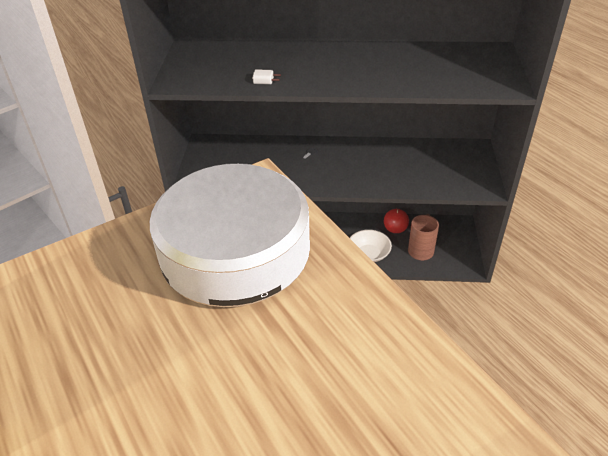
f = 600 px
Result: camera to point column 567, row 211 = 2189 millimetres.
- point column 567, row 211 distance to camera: 2189 millimetres
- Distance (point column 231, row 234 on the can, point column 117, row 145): 2305 millimetres
